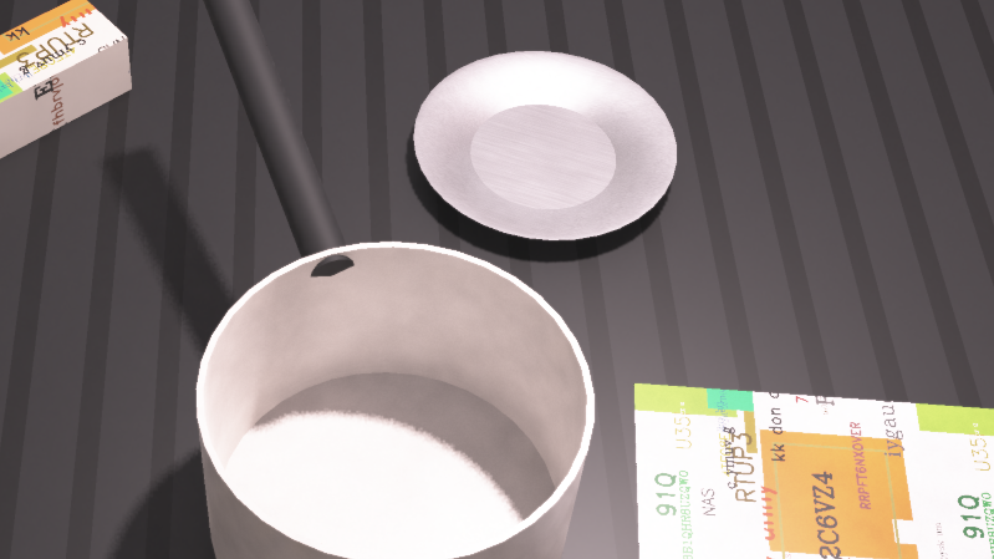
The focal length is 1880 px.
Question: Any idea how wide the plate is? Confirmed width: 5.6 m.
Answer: That 5.6 m doesn't fit this picture. I'd estimate 5.6 inches.

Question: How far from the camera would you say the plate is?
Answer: Roughly 40.6 inches.

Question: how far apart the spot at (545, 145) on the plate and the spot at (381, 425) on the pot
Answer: approx 8.3 inches

